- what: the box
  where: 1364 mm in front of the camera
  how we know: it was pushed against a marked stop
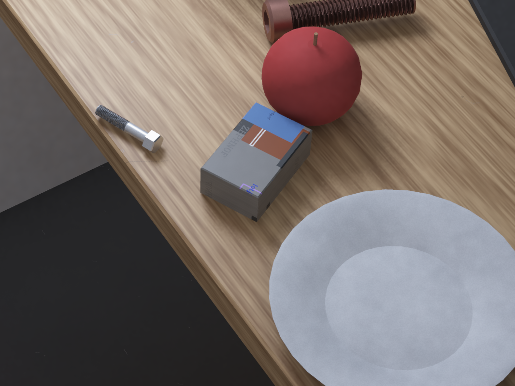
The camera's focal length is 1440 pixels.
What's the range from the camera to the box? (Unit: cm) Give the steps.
Depth = 136.4 cm (given)
So the depth is 136.4 cm.
